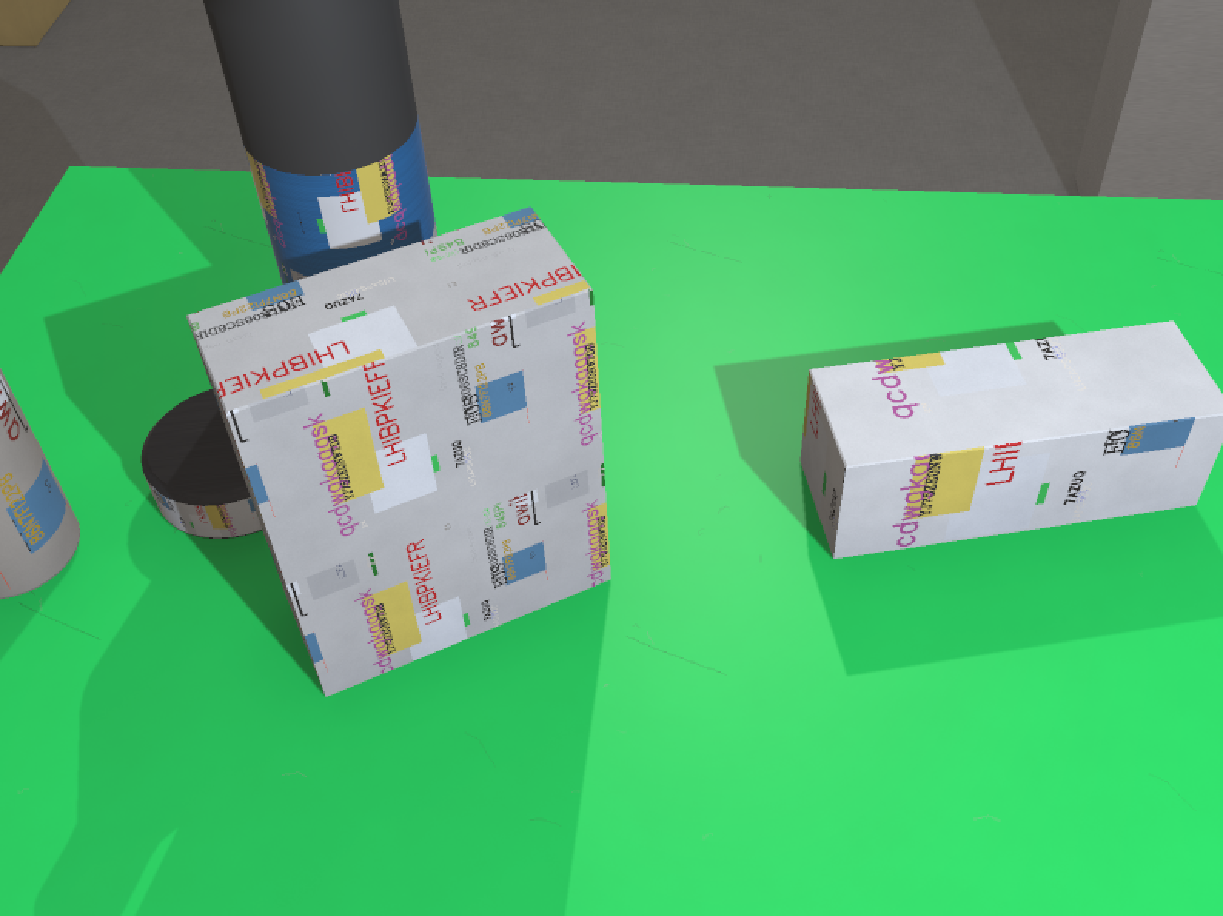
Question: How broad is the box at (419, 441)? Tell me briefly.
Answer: 14.8 cm, roughly.

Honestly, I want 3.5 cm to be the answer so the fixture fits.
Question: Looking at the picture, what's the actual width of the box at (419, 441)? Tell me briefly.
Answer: That'd be about 14.8 cm.

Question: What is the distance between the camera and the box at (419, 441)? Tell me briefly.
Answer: That's 54 cm.

